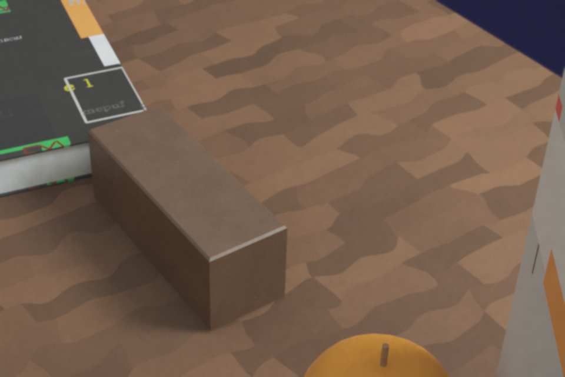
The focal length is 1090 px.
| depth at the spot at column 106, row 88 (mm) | 602 |
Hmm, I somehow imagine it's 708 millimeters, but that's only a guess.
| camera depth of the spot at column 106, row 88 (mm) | 602 |
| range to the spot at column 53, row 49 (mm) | 632 |
